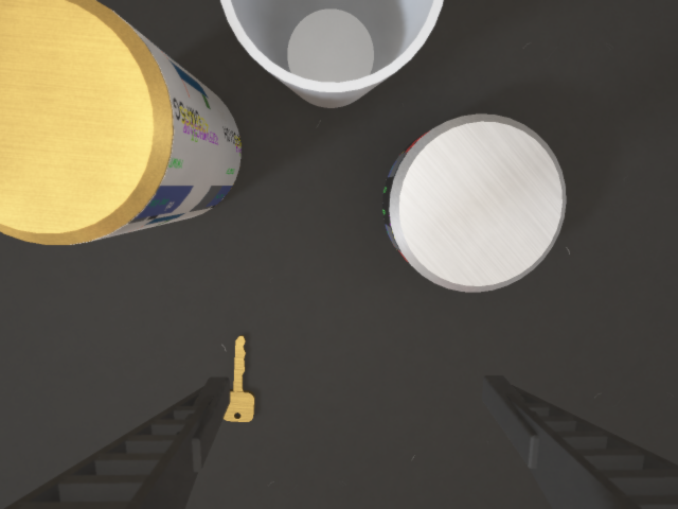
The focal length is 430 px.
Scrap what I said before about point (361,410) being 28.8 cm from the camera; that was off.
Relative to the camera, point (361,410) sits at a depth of 25.6 cm.
